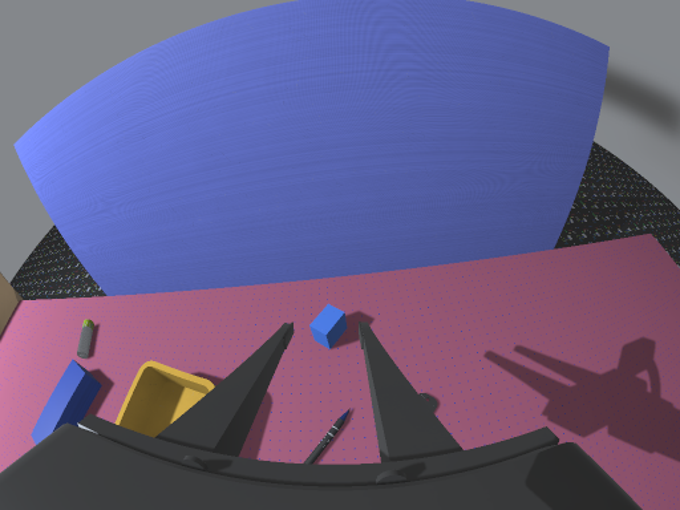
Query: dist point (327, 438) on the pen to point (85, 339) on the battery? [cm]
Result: 41.2
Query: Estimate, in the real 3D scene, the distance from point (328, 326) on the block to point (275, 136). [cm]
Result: 41.6
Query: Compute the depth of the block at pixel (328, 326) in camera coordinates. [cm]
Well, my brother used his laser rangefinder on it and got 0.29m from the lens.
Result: 29
